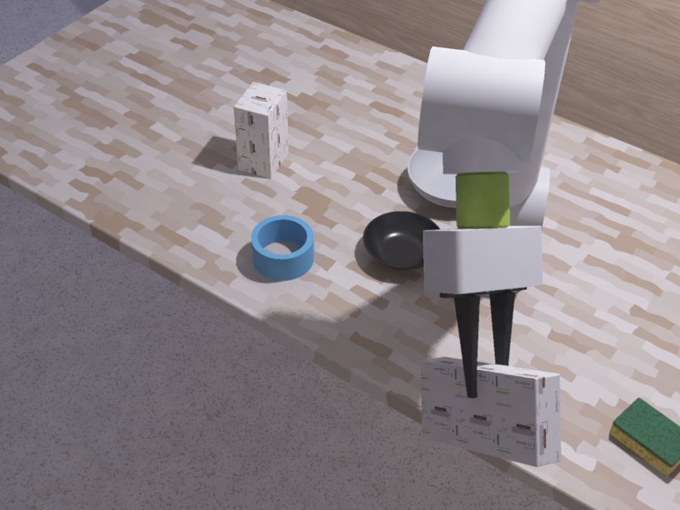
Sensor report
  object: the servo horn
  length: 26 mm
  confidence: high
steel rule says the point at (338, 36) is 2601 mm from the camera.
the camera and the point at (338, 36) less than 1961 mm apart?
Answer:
No.
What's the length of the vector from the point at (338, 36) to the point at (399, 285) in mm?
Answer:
905 mm.
